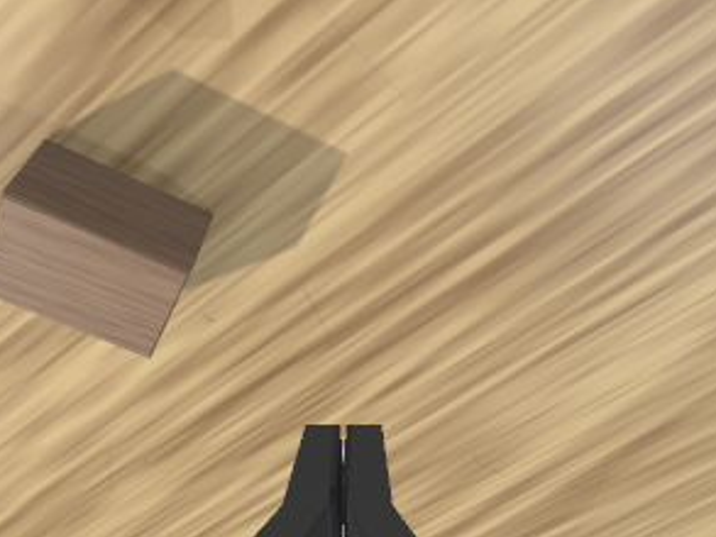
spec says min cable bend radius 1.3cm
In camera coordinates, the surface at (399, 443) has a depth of 31cm.
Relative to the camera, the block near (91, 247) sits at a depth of 24cm.
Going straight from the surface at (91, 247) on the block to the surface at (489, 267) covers 11cm.
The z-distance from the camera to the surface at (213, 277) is 28cm.
